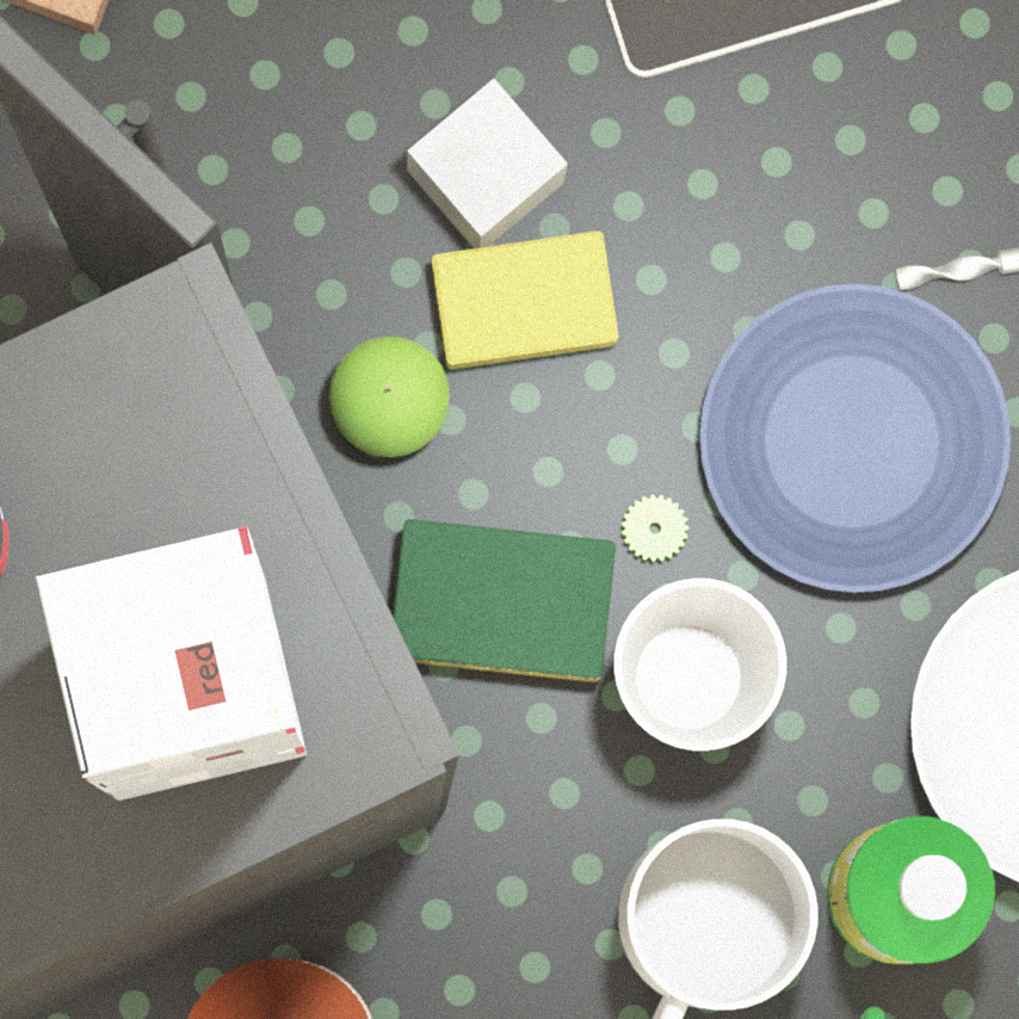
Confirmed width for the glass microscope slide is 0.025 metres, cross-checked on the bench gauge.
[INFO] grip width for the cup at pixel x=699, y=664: 0.08 metres
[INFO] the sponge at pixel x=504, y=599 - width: 0.07 metres
